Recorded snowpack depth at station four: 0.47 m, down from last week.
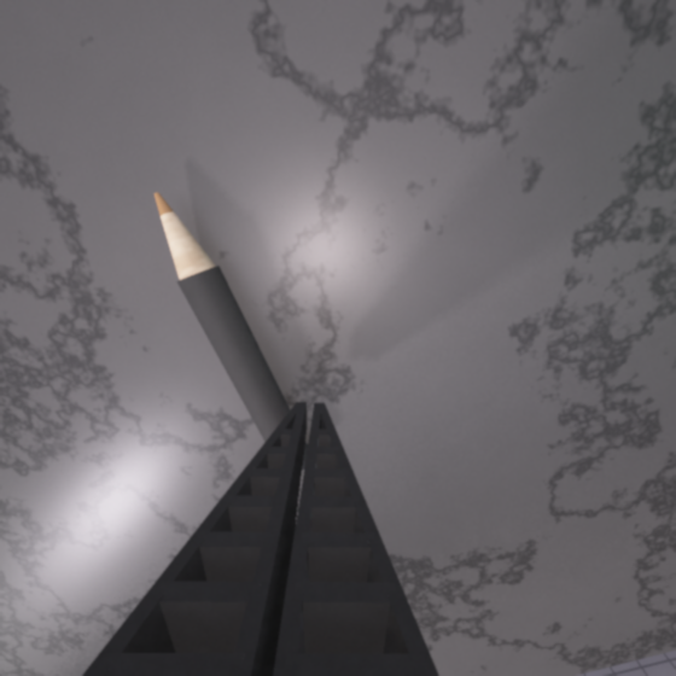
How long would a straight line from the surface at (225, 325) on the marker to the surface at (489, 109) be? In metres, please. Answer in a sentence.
As the crow flies, the surface at (225, 325) on the marker to the surface at (489, 109) is 0.13 m.

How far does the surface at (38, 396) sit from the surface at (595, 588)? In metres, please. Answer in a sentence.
Taking depth into account, the surface at (595, 588) and the surface at (38, 396) are 0.36 m apart.

